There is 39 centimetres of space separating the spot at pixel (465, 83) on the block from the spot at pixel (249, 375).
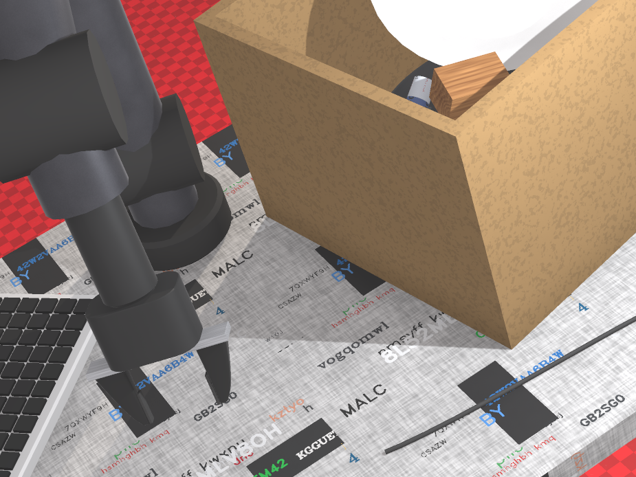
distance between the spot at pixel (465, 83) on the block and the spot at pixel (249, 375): 39 centimetres.
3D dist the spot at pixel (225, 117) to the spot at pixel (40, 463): 248.3 centimetres.
